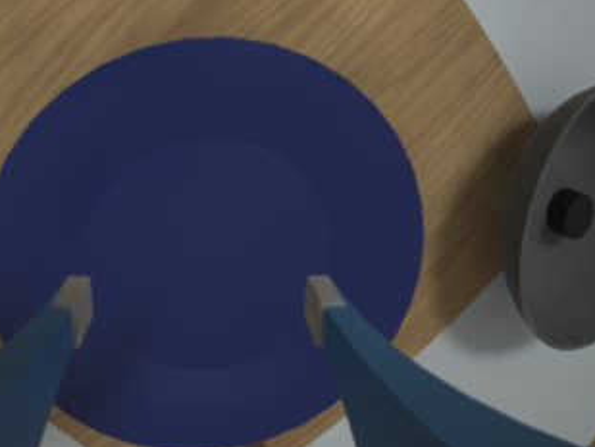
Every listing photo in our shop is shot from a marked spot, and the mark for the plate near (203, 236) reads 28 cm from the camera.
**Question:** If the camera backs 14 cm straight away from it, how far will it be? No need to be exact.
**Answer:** 42 cm

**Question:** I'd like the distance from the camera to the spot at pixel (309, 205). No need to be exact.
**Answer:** Around 29 cm

